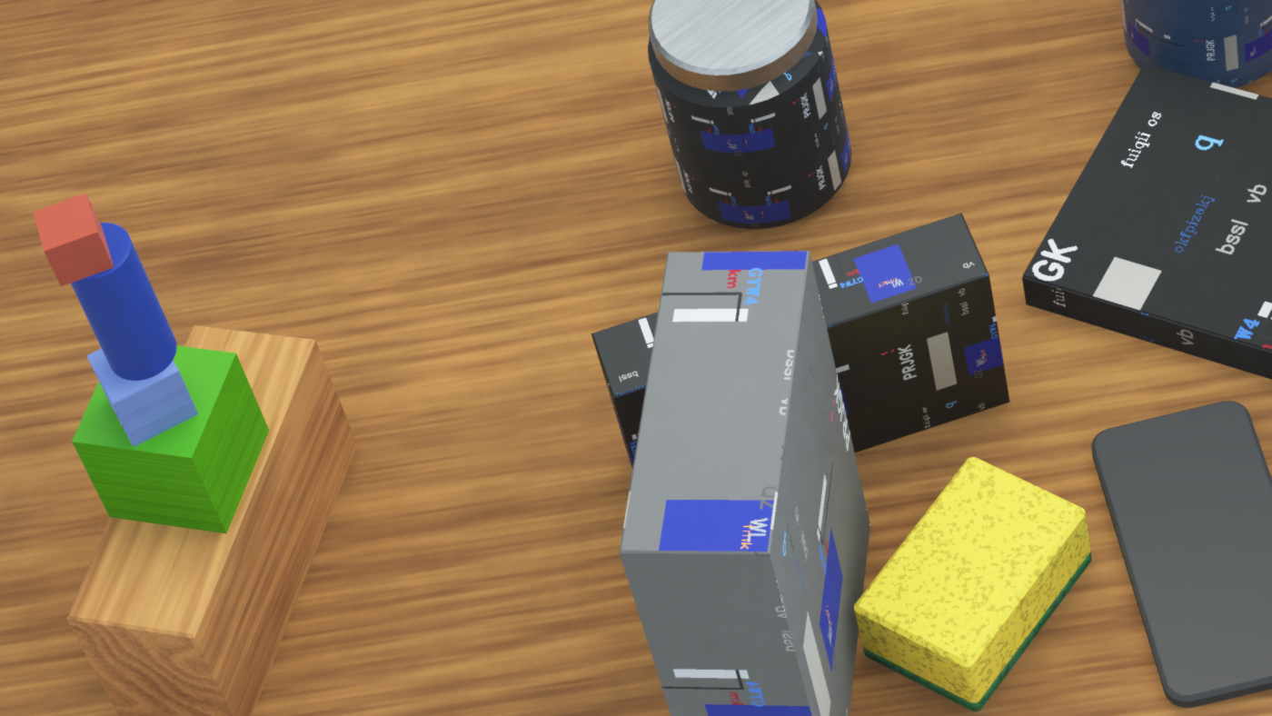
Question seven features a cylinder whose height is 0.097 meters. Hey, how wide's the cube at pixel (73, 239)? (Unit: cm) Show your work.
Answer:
Distance ≈ 144.6 cm
Edge pixels: (43, 250), (101, 229)
Size in pixels = sqrt((101 - 43)^2 + (250 - 229)^2) = 62 px
Focal length ≈ 3670 px
Physical size = distance * size in pixels / focal length = 144.6 * 62 / 3670 = 2.4 cm
